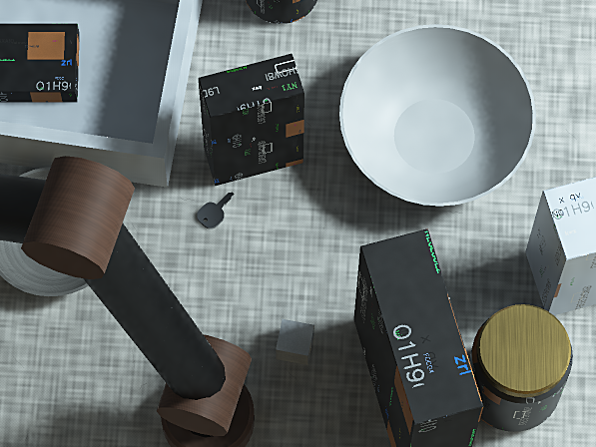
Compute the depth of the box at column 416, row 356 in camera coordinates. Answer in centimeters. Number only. 203
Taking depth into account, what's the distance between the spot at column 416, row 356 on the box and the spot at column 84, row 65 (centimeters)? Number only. 51
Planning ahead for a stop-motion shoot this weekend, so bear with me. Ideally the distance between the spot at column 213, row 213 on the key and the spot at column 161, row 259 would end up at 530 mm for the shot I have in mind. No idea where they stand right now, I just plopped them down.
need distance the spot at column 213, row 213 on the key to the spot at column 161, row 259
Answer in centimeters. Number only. 7
